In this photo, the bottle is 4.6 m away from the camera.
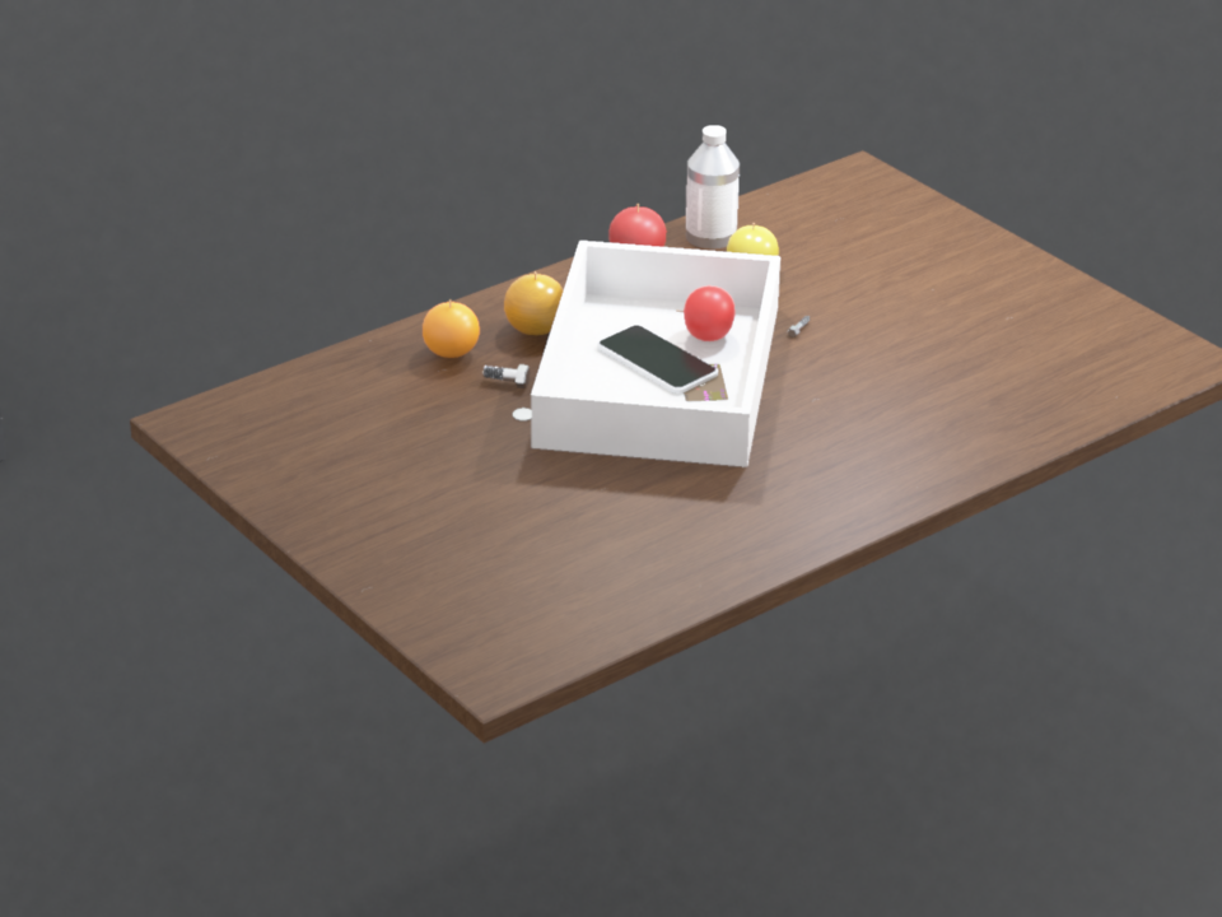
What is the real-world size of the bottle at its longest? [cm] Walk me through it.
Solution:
Depth = 460.0 cm (from the question)
Edge pixels: (710, 248), (714, 127)
Apparent span = √((714 - 710)² + (248 - 127)²) = 121 px
Focal length ≈ 2880 px
True span = depth · apparent span / focal length = 460.0 · 121 / 2880 = 19.3 cm
